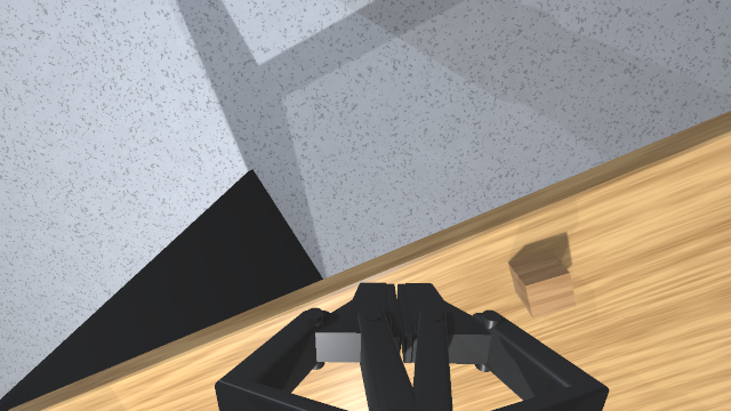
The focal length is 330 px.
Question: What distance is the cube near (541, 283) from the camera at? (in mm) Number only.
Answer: 238

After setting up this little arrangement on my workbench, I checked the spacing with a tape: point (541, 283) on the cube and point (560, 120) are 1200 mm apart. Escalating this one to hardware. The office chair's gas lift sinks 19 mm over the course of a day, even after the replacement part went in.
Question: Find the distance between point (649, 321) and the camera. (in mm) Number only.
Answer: 316

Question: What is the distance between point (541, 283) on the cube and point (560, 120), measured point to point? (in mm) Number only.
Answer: 1200

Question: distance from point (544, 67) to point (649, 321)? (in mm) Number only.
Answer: 1093

